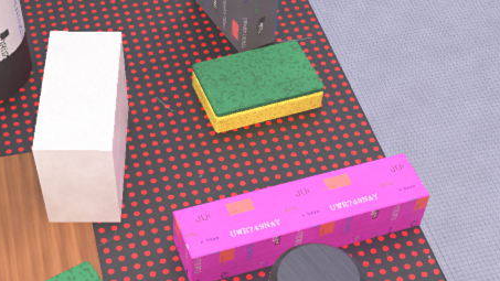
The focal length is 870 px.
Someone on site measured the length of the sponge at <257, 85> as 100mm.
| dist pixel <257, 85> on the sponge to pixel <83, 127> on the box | 177mm |
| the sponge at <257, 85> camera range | 722mm |
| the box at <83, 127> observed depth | 610mm |
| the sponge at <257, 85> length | 100mm |
